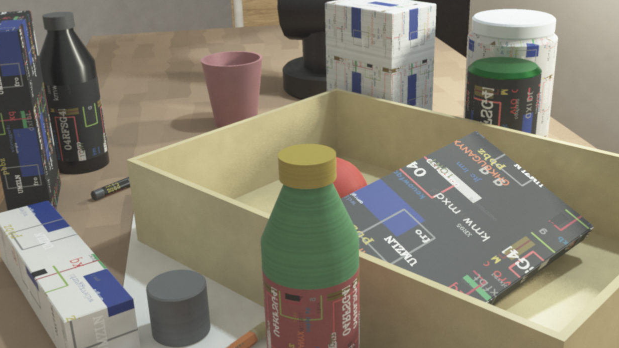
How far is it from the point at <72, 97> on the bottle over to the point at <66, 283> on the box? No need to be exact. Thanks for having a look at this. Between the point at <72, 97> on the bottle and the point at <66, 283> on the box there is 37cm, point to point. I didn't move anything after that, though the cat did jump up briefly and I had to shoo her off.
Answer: 37cm
